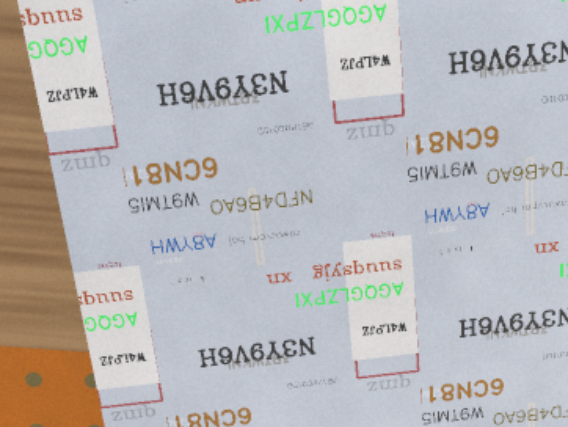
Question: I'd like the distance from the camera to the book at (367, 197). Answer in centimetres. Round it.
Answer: roughly 18cm

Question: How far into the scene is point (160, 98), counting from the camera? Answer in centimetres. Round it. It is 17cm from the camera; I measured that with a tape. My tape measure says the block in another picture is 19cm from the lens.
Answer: 17cm

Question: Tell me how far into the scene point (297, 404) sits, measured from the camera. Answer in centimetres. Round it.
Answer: roughly 19cm

